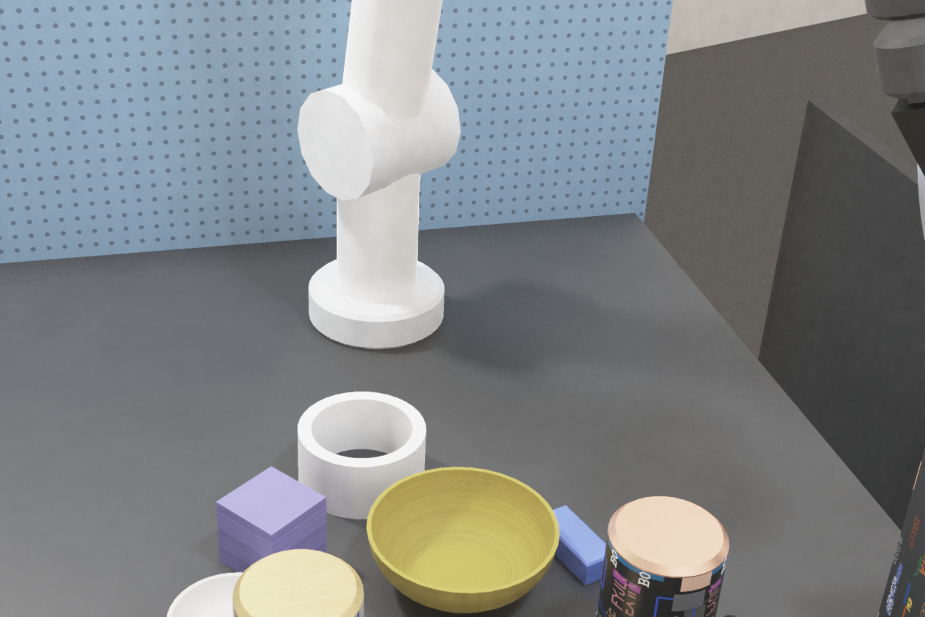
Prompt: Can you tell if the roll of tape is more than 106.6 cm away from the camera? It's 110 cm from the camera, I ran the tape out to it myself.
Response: Yes

